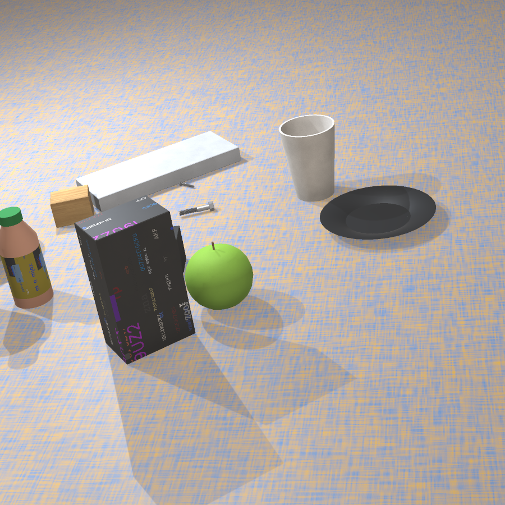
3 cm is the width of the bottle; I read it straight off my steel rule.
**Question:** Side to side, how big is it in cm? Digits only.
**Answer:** 3

